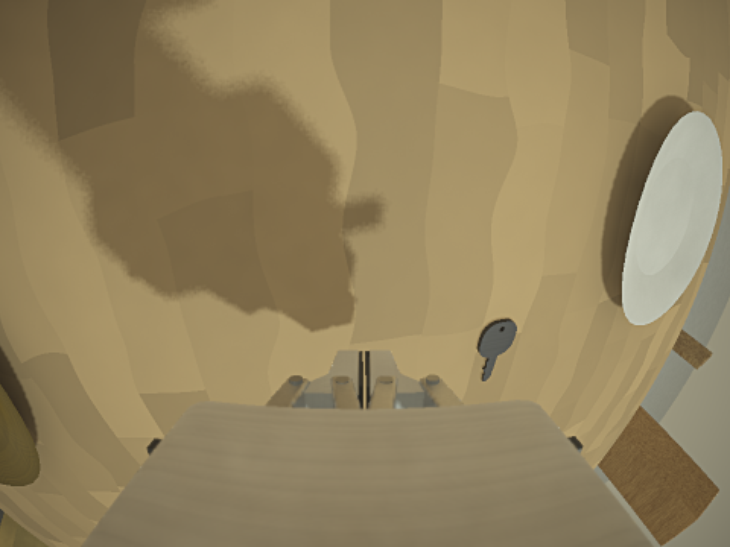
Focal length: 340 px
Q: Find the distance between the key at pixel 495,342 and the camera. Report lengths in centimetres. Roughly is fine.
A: 19
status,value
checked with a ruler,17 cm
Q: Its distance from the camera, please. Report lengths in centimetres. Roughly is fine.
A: 17
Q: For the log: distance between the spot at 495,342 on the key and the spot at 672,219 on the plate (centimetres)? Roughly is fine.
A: 17
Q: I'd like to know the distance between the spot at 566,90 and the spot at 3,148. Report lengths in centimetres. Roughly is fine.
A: 23
